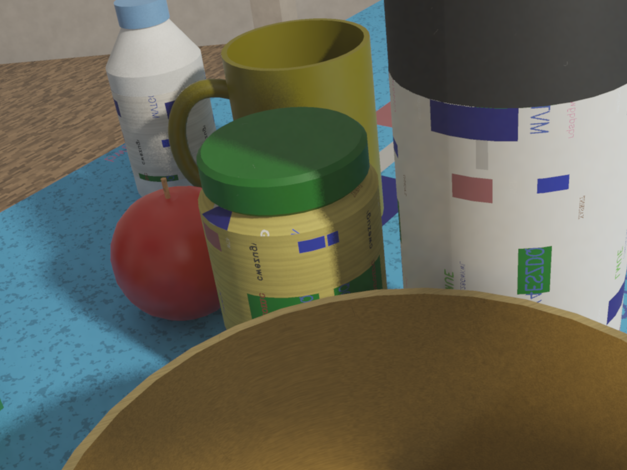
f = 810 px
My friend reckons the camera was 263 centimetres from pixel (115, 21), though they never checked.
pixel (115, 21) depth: 287.8 centimetres
